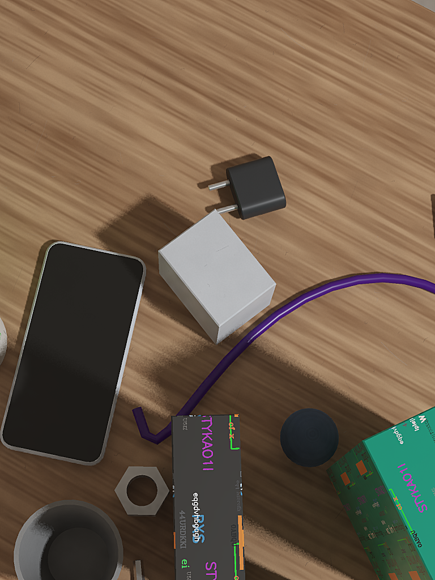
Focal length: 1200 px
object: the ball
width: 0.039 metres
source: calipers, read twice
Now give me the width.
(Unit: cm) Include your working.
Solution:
Actual size ≈ 3.9 cm (given)
No estimate is needed, so the answer is 3.9 cm.
